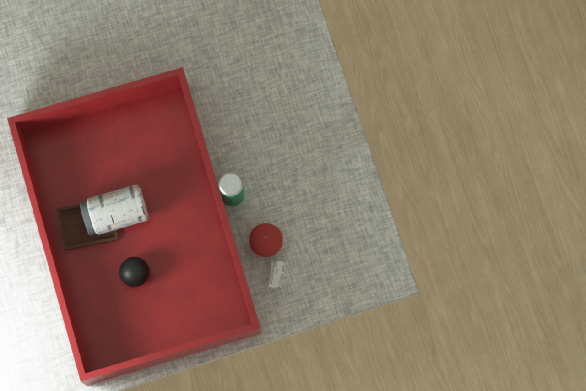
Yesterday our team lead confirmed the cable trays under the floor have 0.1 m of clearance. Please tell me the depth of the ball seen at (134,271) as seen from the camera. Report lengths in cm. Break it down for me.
Real size ≈ 6.6 cm
Opposite edges: (119, 271), (149, 271)
Size in the image = 149 - 119 = 30 px
Focal length ≈ 1850 px
Depth = focal length · real size / size in the image = 1850 · 6.6 / 30 = 407.0 cm
